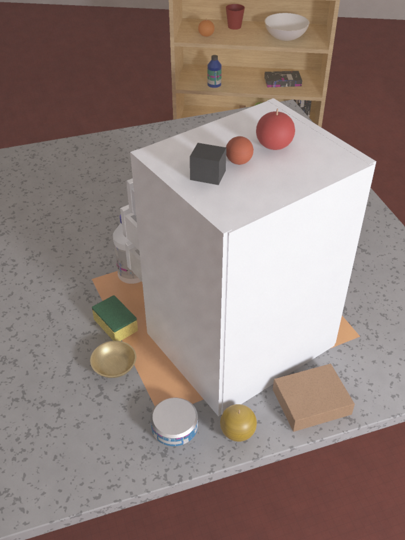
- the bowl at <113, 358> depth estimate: 1.257 m
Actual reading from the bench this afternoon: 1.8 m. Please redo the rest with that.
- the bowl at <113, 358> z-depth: 1.8 m
